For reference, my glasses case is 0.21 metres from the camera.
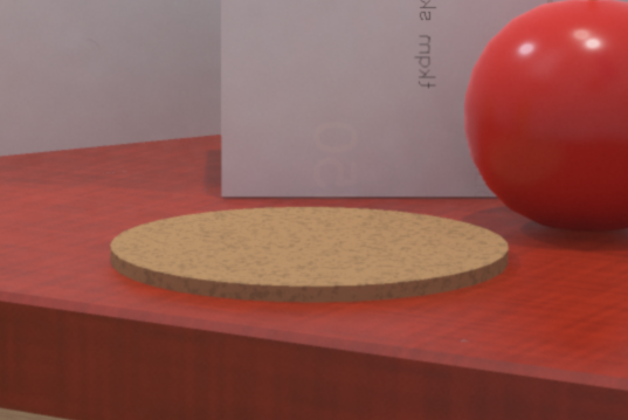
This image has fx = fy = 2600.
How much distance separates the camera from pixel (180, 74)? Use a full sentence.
The camera is separated from pixel (180, 74) by 0.87 metres.
